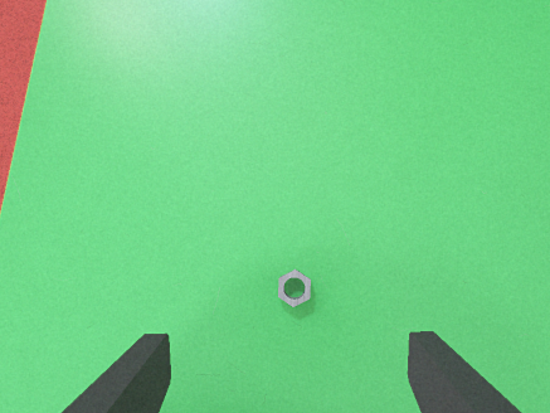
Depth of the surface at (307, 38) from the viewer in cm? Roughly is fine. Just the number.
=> 23
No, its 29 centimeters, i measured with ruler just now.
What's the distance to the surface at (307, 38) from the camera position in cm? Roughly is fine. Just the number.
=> 29
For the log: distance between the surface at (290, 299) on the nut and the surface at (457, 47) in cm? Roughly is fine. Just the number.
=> 21
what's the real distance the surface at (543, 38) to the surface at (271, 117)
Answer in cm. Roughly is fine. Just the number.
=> 20
